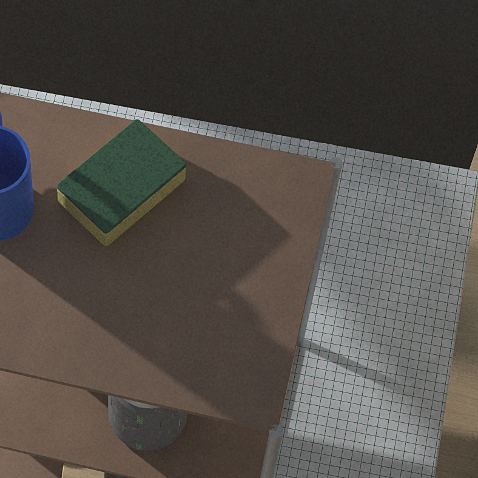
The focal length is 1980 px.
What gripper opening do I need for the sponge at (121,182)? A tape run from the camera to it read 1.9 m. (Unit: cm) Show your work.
Depth = 190.0 cm (given)
Opposite edges: (96, 151), (147, 211)
Apparent size = √((147 - 96)² + (211 - 151)²) = 79 px
Physical size = depth · apparent size / focal length = 190.0 · 79 / 1980 = 7.6 cm
